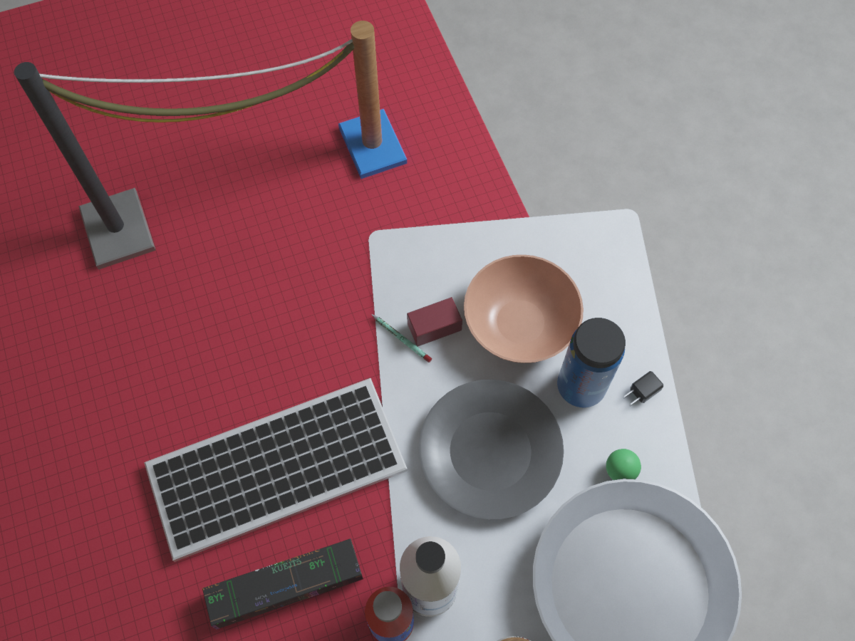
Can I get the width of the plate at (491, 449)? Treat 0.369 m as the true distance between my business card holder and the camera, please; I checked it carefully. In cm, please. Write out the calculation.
Distance from the camera ≈ 121.6 cm
Endpoints: (419, 449), (563, 449)
Size in the image = 563 − 419 = 144 px
Focal length ≈ 980 px
Physical size = distance from the camera × size in the image / focal length = 121.6 × 144 / 980 = 17.9 cm
